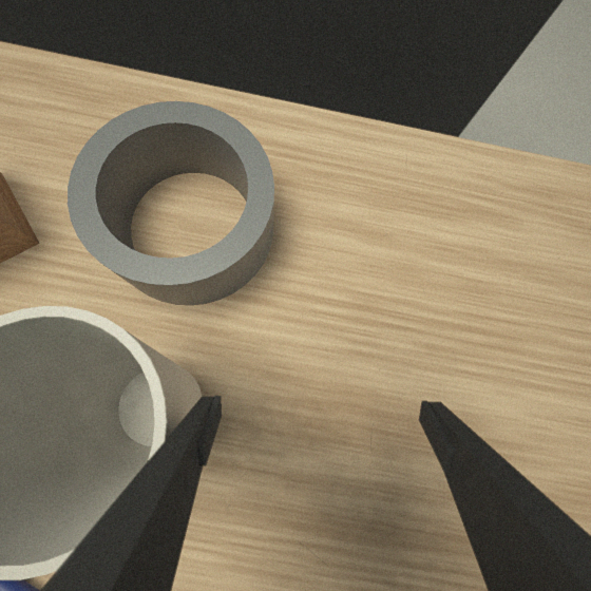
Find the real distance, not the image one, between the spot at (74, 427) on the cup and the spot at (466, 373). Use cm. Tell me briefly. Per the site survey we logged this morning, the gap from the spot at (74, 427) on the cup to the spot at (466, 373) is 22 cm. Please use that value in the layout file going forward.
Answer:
22 cm
